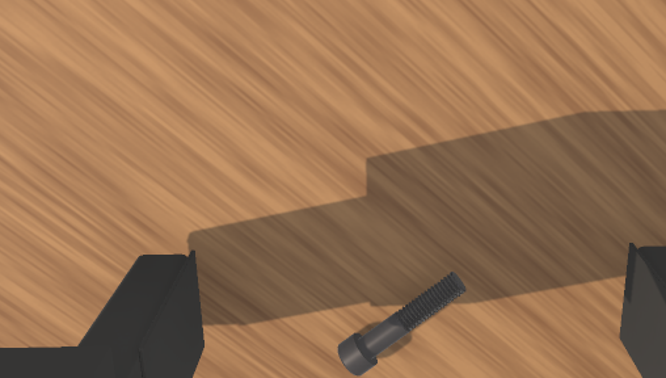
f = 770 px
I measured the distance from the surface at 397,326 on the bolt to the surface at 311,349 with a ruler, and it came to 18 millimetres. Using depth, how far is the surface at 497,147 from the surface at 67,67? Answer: Approximately 70 millimetres
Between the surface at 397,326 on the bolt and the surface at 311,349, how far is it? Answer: 18 millimetres
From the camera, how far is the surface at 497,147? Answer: Approximately 125 millimetres
